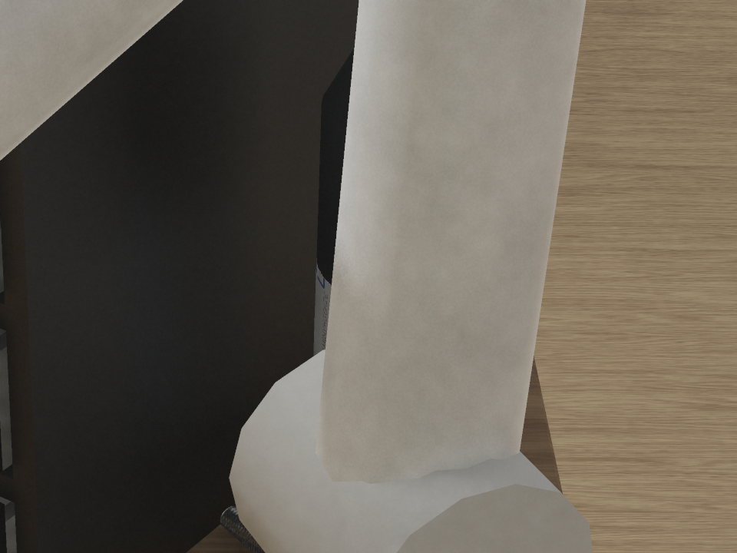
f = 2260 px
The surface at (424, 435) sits 769 millimeters from the camera.
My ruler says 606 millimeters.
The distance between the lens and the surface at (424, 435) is 606 millimeters.
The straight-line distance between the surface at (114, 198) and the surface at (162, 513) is 143 millimeters.
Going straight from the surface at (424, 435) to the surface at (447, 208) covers 68 millimeters.
